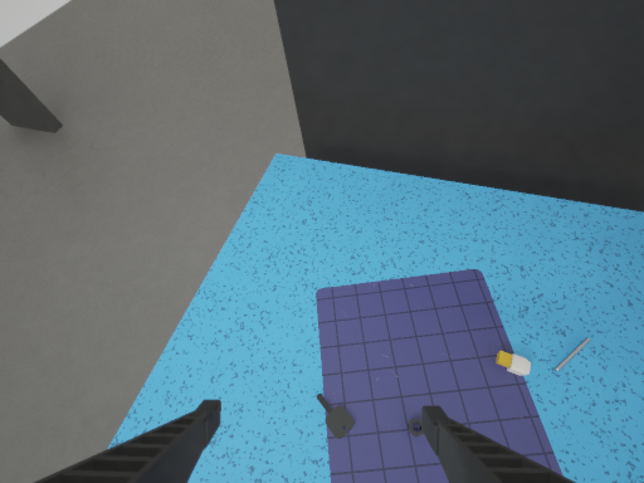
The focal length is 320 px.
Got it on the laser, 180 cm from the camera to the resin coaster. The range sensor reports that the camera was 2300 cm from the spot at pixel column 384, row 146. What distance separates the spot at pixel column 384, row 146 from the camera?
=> 2300 cm can't be right. It looks like about 70.2 cm.
